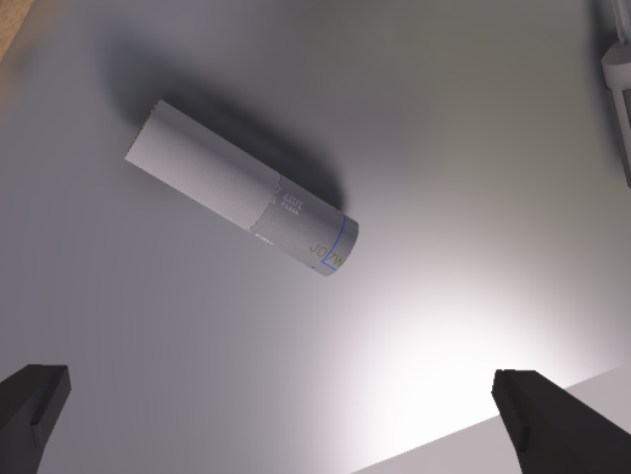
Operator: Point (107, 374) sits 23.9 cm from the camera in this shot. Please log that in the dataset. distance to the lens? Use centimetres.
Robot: 23.9 cm.
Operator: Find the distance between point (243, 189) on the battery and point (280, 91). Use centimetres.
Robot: About 3.3 cm.
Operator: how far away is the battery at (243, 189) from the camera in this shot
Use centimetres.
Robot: About 18.4 cm.
